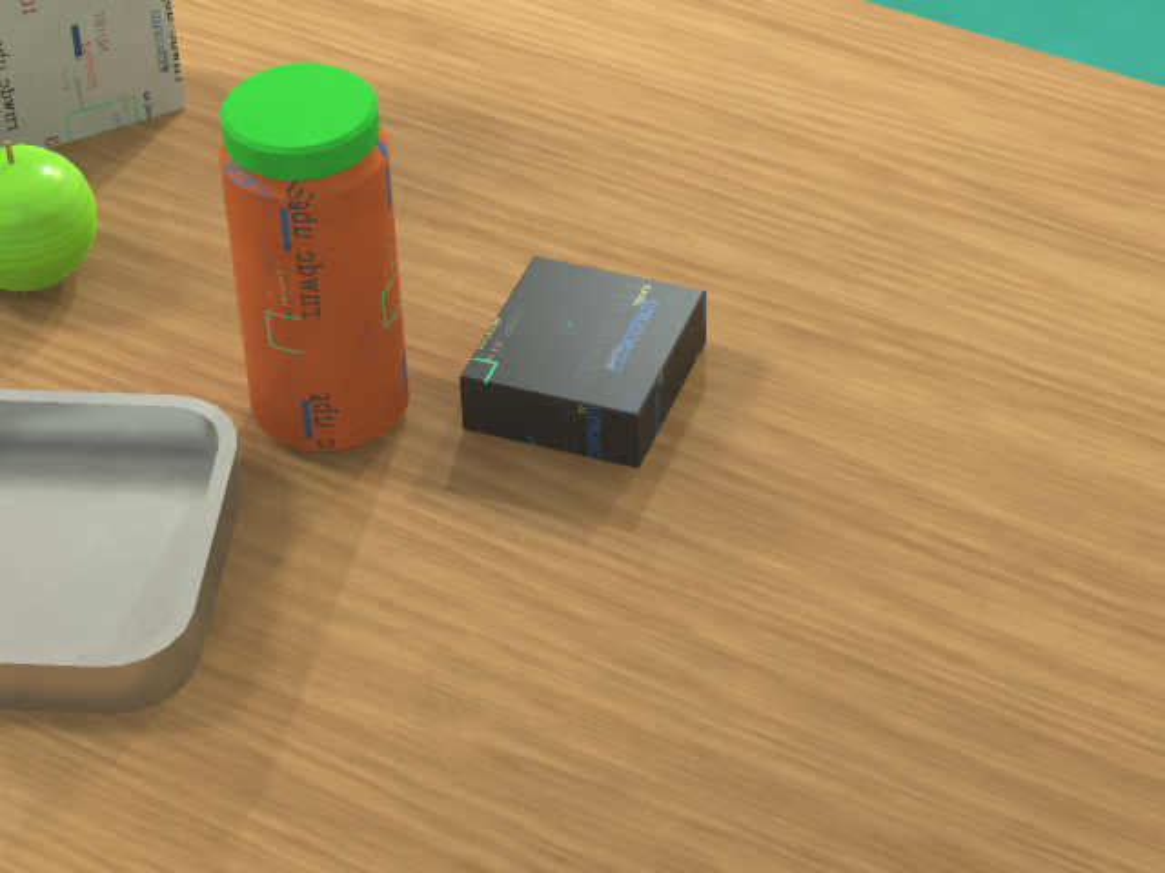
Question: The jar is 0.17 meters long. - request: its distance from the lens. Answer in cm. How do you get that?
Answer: Real size ≈ 17.0 cm, as given
Opposite edges: (292, 63), (340, 450)
Apparent size = √((340 - 292)² + (450 - 63)²) = 390 px
Focal length ≈ 3050 px
Depth = focal length · real size / apparent size = 3050 · 17.0 / 390 = 132.9 cm
